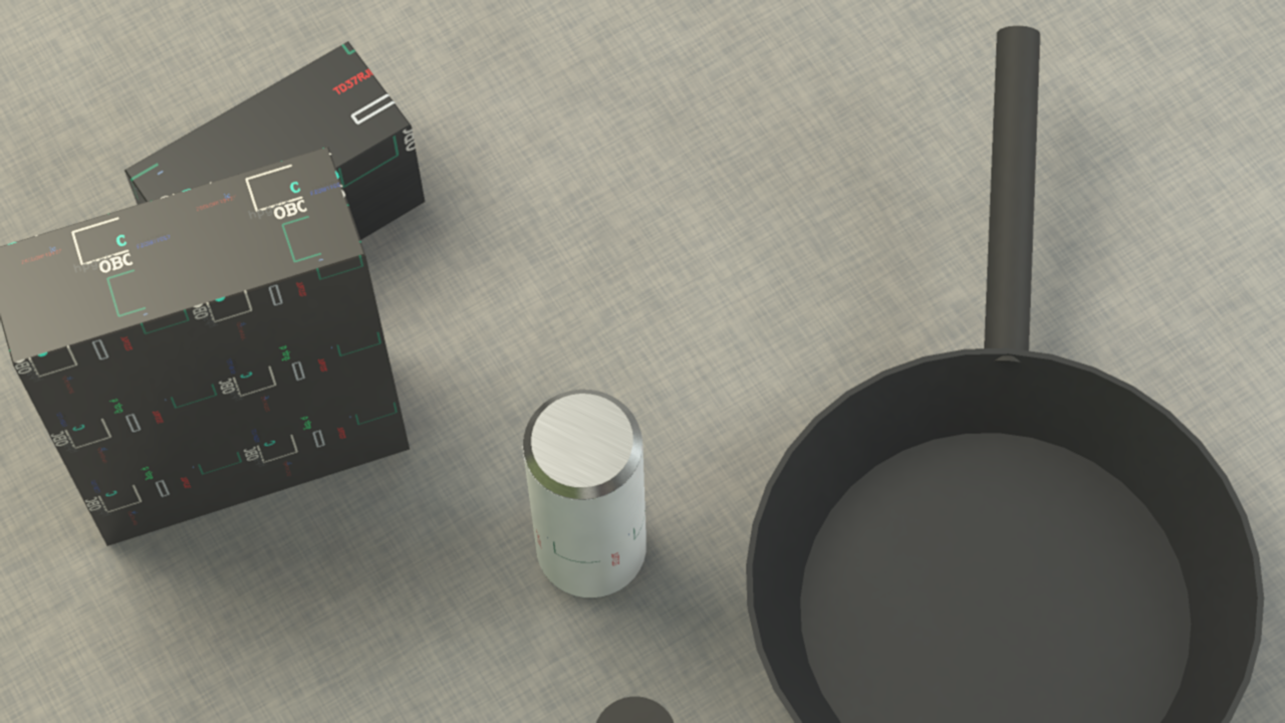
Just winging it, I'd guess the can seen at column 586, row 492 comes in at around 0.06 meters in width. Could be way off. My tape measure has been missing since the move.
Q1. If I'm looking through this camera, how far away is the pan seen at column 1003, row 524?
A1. 1.35 meters

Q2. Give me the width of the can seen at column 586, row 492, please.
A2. 0.05 meters

